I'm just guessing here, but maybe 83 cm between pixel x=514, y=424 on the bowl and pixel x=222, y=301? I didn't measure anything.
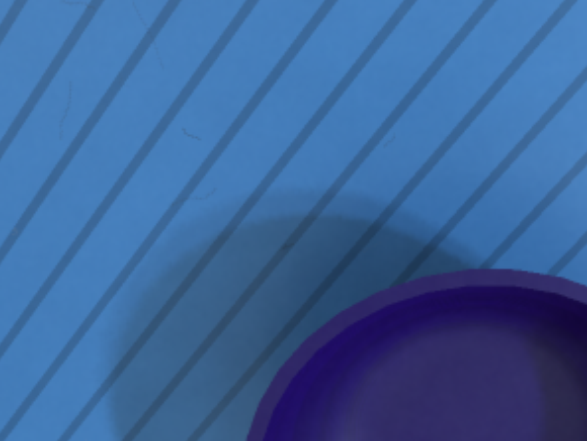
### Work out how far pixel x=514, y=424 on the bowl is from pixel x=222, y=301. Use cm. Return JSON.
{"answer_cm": 7}

